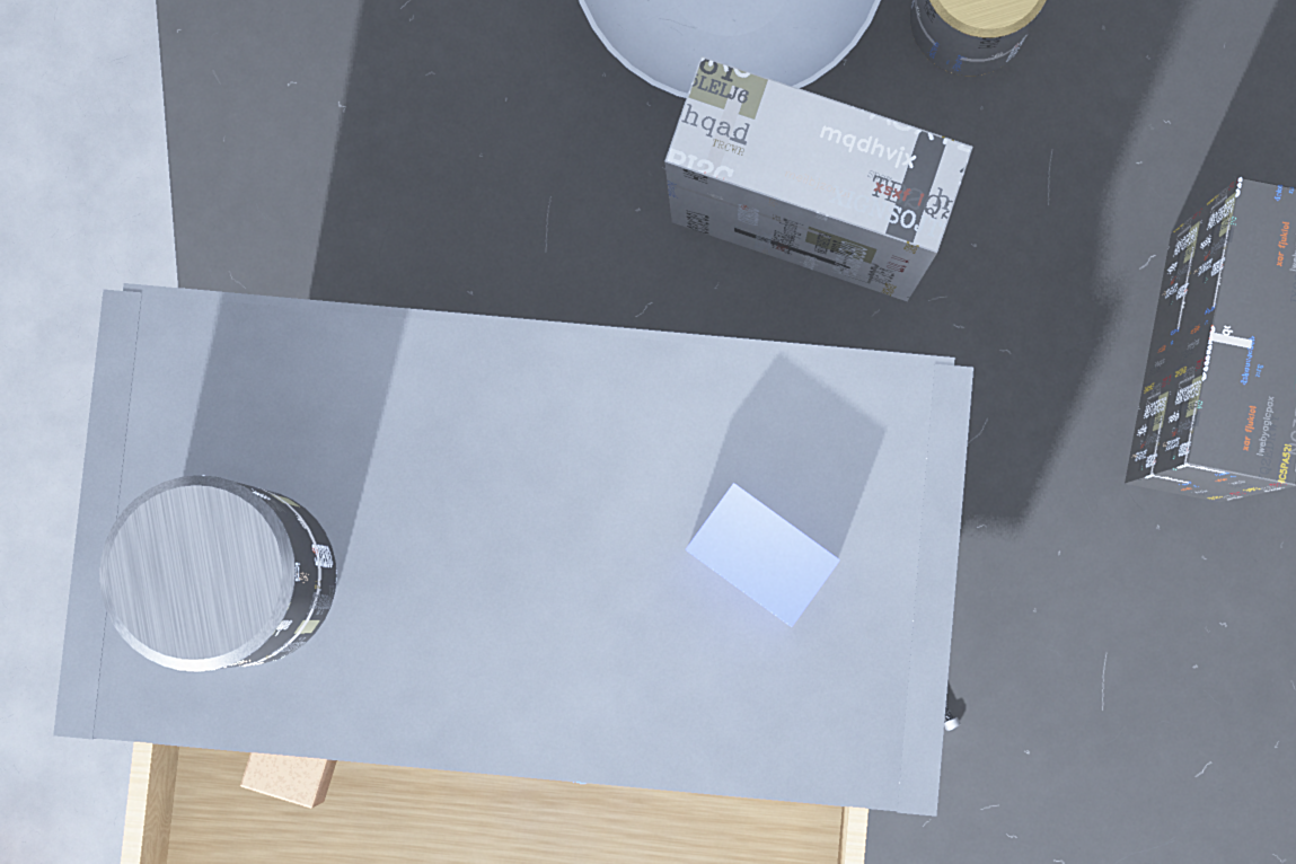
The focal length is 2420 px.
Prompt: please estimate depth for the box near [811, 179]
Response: 129.3 cm

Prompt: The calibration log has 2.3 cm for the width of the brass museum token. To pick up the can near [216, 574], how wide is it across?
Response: 7.2 cm

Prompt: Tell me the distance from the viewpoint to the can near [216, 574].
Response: 91.2 cm

